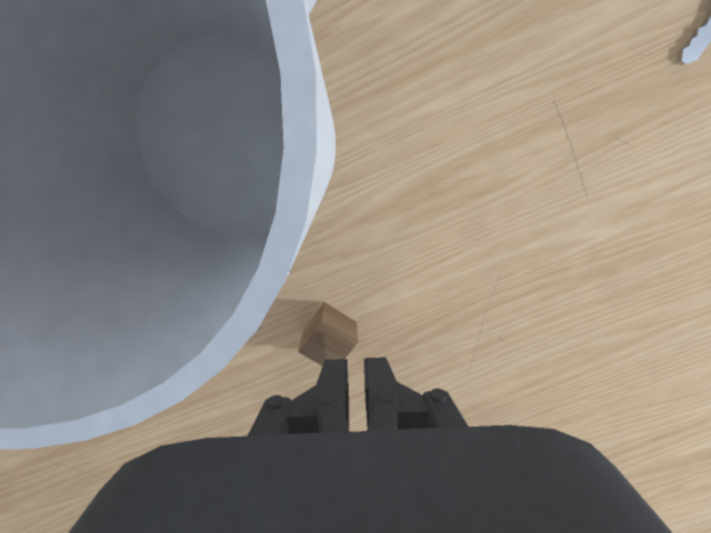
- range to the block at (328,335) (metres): 0.135
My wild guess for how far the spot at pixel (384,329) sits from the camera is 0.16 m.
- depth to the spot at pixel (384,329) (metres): 0.155
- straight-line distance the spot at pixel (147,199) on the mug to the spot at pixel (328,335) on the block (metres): 0.082
